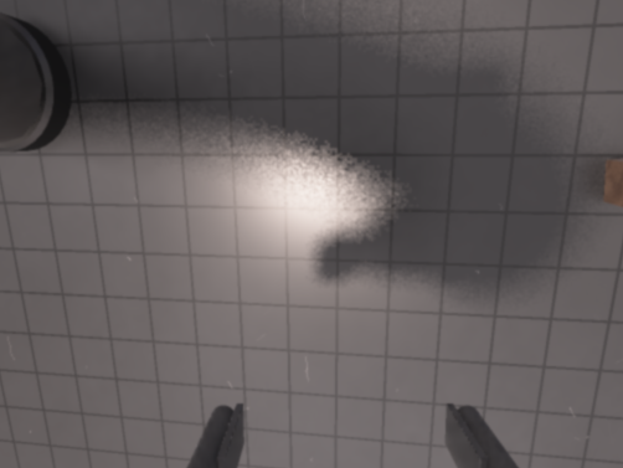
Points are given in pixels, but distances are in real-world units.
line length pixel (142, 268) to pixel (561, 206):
295 millimetres
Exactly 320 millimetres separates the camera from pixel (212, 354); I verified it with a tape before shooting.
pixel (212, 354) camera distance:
320 millimetres
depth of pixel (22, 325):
339 millimetres
